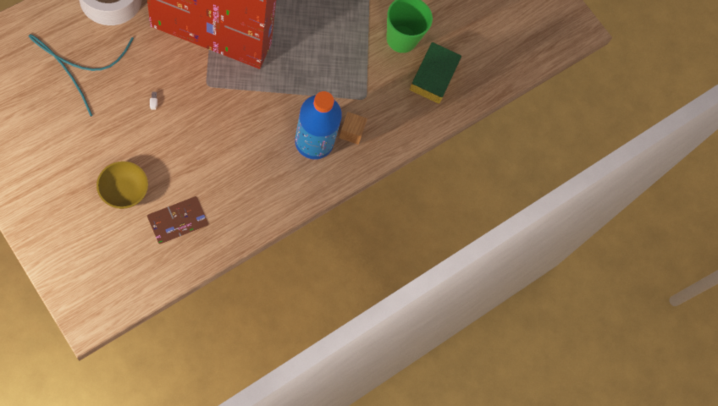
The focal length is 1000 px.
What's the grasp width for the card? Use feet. approx. 0.2ft
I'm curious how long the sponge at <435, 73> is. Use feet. approx. 0.3ft
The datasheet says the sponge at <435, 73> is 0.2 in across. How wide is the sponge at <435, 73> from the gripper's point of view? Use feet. It looks closer to 0.2ft, so I'd double-check that 0.2 in.
